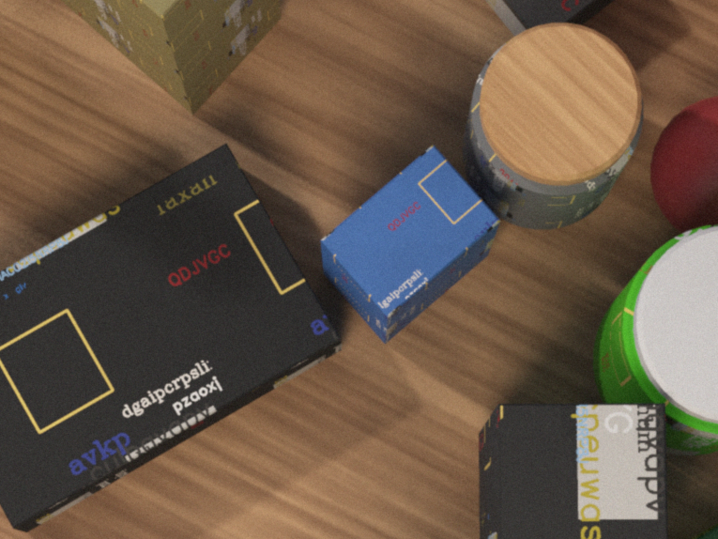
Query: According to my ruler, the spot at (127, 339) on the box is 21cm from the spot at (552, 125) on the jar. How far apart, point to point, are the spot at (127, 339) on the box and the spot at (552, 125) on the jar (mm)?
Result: 210 mm
